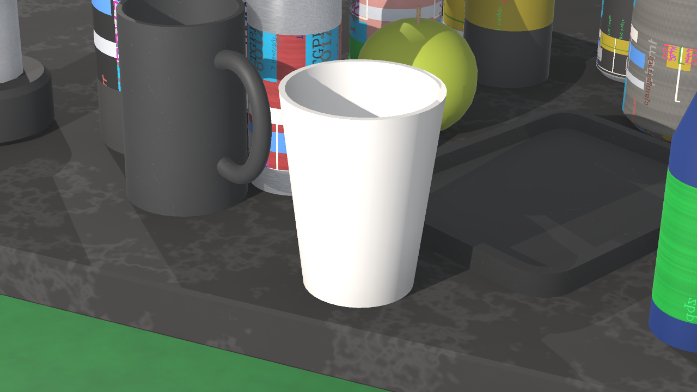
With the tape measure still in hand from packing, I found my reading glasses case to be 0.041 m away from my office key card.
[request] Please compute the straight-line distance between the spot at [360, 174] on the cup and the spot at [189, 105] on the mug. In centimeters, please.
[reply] Approximately 13.7 centimetres.
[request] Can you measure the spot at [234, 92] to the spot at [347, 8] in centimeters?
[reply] 36.3 centimetres or so.
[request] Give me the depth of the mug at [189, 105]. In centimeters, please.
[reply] The mug at [189, 105] sits about 72.9 centimetres away.
